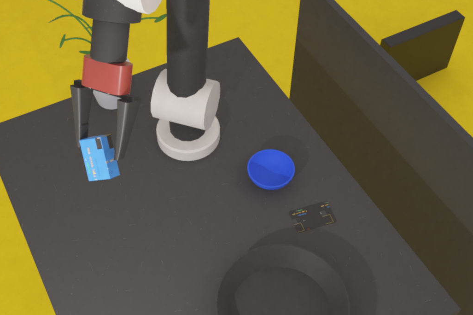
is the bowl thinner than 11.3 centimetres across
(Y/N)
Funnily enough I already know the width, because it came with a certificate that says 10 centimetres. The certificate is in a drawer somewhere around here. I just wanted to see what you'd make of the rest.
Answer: Y.
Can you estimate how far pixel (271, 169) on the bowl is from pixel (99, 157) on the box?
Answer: 51.7 centimetres
